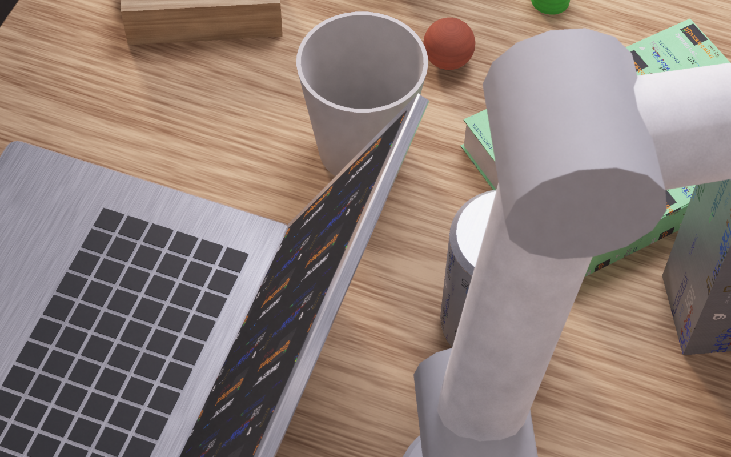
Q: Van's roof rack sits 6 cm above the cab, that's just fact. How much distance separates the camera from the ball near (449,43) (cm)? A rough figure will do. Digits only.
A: 102
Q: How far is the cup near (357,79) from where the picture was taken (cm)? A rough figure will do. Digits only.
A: 99
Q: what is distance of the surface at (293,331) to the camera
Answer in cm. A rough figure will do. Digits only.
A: 74
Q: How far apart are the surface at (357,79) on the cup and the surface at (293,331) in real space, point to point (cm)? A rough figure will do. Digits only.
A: 30
